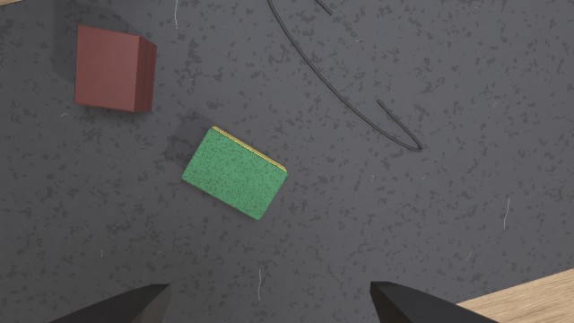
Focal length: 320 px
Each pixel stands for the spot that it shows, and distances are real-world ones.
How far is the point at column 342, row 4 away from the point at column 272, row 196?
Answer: 23.7 cm
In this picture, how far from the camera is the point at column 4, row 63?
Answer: 34.6 cm
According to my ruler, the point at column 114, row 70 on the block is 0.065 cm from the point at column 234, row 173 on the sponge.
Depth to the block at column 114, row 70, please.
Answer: 30.4 cm
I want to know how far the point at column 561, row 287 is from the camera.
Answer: 127.5 cm
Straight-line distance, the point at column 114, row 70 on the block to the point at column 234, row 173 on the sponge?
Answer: Roughly 15.5 cm. The 0.065 cm figure must have the wrong number or unit.
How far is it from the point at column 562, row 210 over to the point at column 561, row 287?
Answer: 117.7 cm
